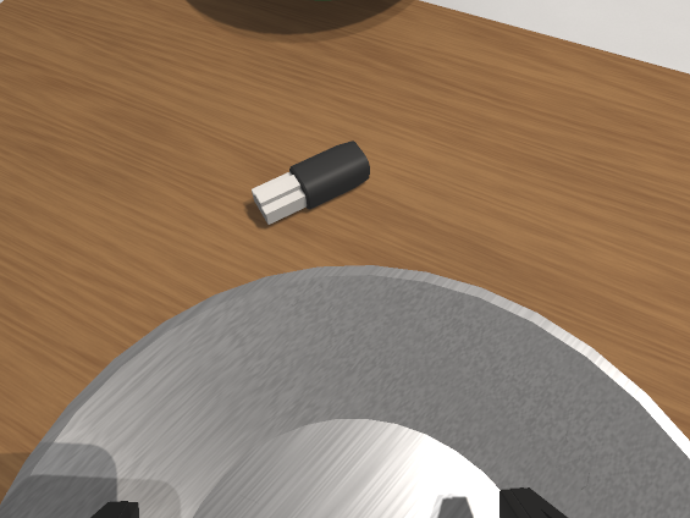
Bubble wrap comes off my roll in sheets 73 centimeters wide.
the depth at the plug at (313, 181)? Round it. about 17 centimeters
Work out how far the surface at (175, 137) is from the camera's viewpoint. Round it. about 19 centimeters
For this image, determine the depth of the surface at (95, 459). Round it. about 12 centimeters
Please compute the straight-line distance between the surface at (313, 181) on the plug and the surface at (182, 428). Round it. about 8 centimeters
